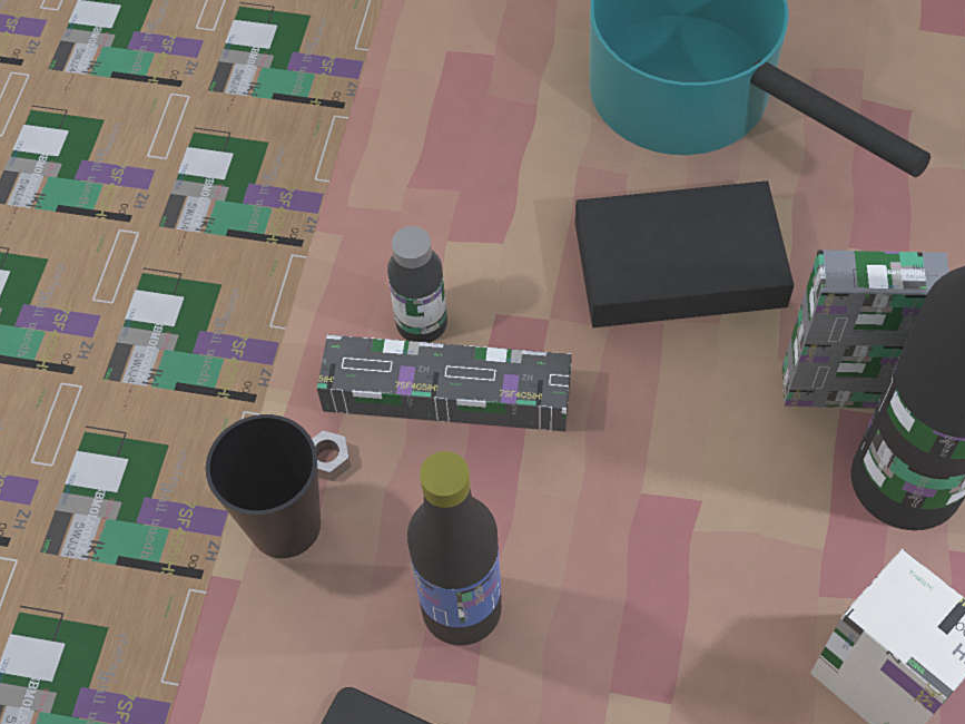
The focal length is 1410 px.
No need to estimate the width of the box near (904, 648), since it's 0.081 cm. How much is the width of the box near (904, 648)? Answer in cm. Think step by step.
0.081 cm can't be right, so I'll go by the picture.
Distance from the camera ~ 90.7 cm
Edges: (852, 605), (953, 690)
Size in pixels = sqrt((953 - 852)**2 + (690 - 605)**2) = 132 px
Physical size = distance from the camera * size in pixels / focal length = 90.7 * 132 / 1410 = 8.5 cm
